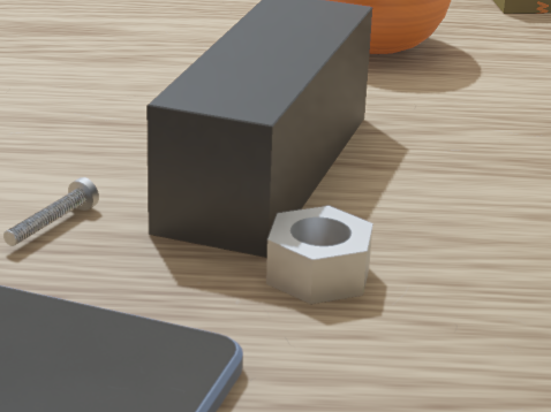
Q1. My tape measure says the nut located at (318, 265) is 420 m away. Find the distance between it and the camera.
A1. About 420 millimeters, going by the photo. Is 420 m a typo?

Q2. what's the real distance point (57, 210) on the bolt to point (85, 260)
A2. Approximately 26 millimeters

